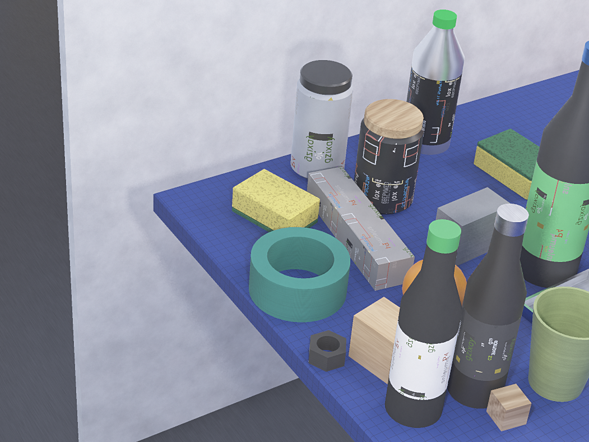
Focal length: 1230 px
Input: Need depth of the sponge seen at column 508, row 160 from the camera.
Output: 5.3 ft
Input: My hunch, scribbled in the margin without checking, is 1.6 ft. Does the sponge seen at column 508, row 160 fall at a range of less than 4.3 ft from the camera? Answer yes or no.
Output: no
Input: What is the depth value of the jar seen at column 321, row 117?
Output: 5 ft
